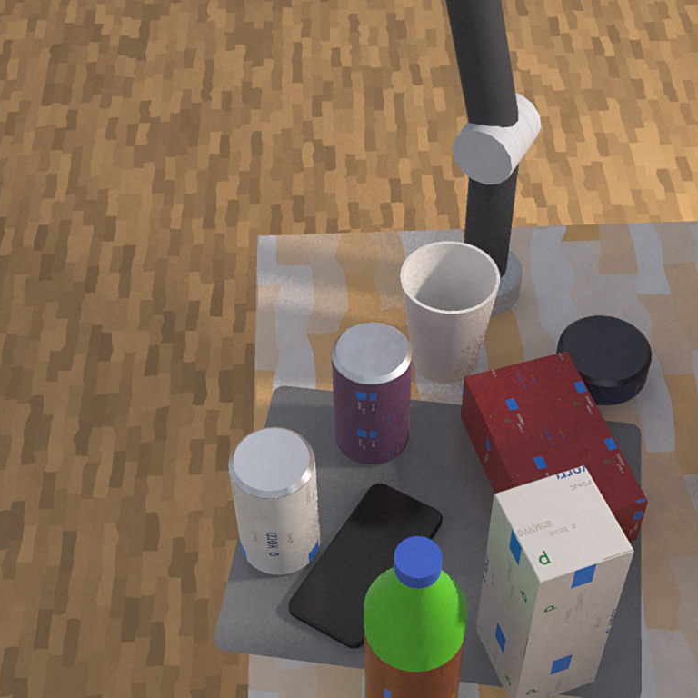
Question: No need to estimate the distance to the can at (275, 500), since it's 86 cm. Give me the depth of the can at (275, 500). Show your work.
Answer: Depth = 86.0 cm (your figure)
Answer: 86.0 cm
